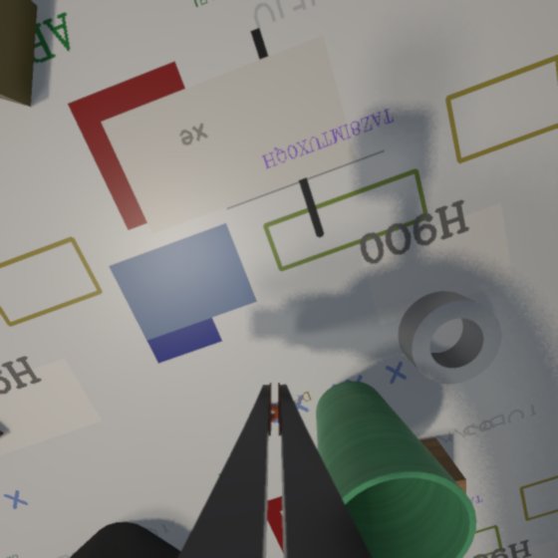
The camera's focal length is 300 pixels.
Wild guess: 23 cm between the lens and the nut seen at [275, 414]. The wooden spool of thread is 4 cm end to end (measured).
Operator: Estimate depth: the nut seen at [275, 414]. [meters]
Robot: Roughly 0.199 m from the viewpoint.
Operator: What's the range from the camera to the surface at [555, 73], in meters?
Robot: That's 0.158 m.
